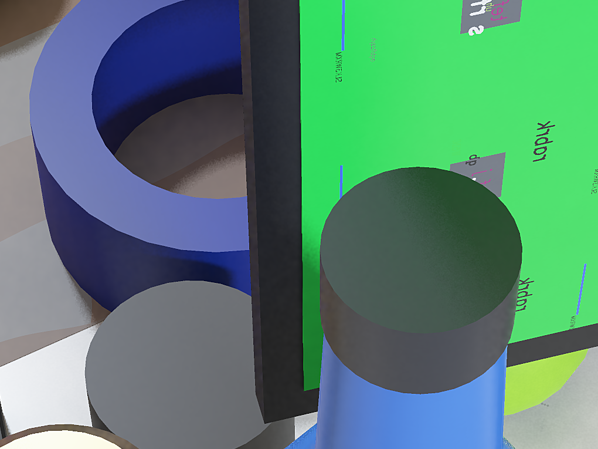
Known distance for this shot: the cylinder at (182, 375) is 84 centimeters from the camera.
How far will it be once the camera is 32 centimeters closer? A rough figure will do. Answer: 52 centimeters
